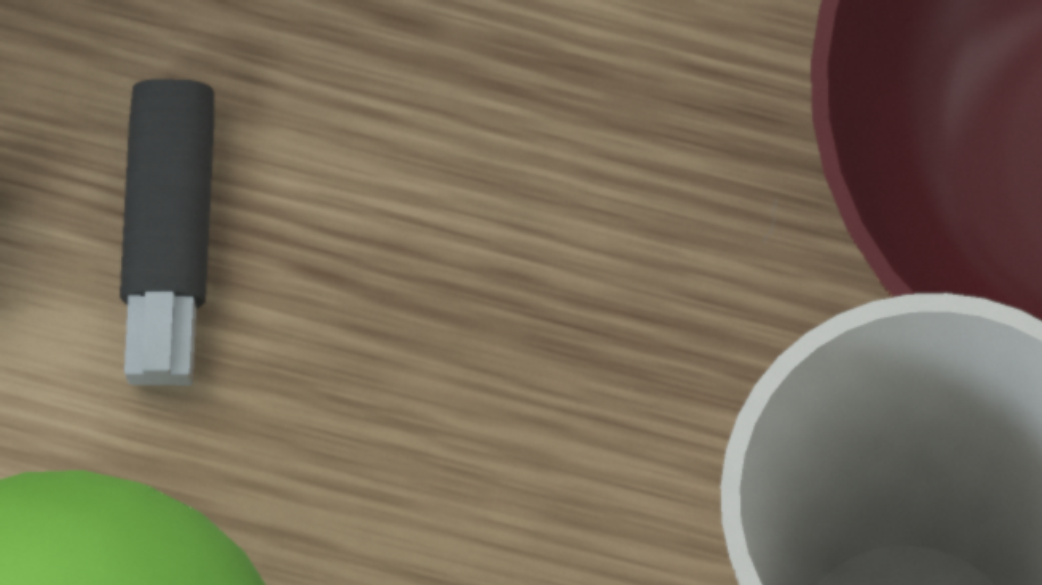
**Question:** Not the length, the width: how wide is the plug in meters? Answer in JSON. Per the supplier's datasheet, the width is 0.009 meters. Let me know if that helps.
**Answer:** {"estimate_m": 0.009}

